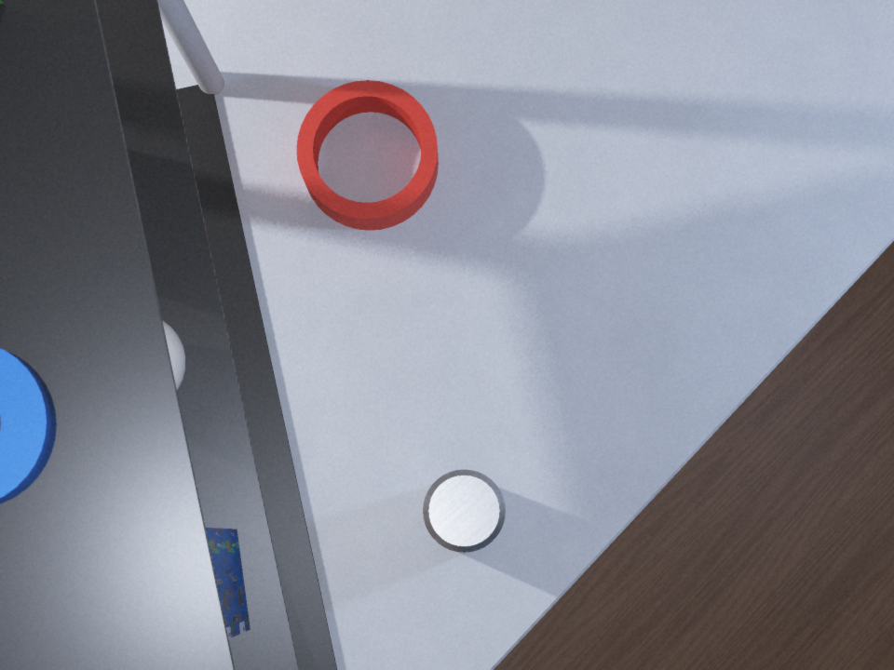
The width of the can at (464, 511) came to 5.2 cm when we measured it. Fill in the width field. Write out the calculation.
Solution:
Real size = 5.2 cm (given)
Answer: 5.2 cm
